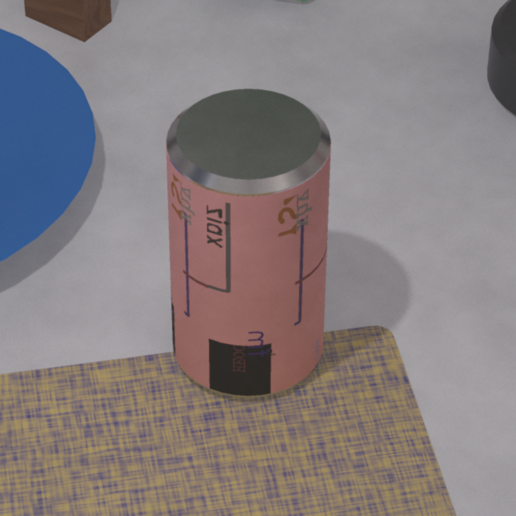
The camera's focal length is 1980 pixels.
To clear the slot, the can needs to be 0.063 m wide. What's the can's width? About 0.065 m.
